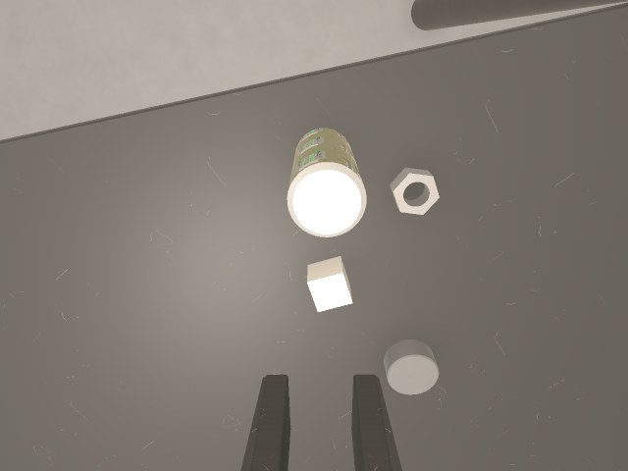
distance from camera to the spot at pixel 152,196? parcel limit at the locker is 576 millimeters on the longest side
418 millimeters
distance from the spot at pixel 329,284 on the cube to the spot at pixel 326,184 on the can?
164 millimeters
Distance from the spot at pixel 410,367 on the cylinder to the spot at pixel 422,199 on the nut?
190 millimeters
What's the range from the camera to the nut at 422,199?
408 millimeters
